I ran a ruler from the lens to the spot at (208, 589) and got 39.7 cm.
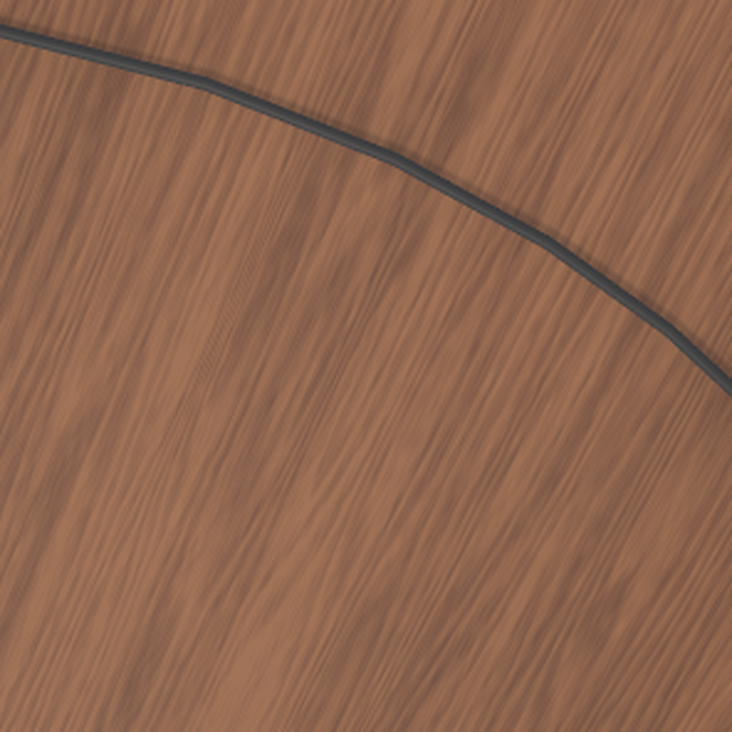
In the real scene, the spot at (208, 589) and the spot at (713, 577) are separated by 18.6 cm, point to point.
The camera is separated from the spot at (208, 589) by 39.7 cm.
